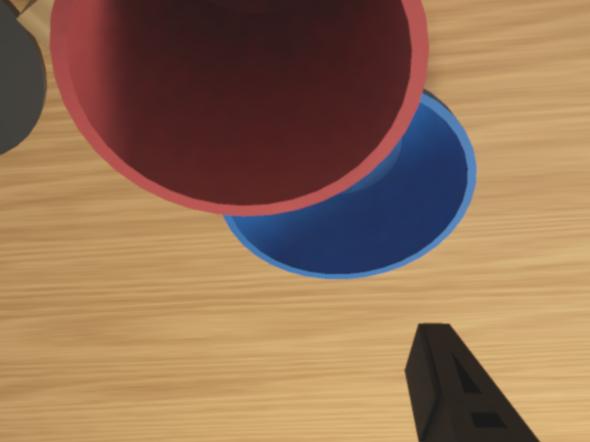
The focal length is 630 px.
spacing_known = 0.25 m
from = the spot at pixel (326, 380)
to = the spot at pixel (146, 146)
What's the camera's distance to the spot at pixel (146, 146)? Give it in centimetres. 13.4
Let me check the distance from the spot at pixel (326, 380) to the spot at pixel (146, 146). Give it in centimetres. 25
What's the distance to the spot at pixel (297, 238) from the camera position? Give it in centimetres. 25.5
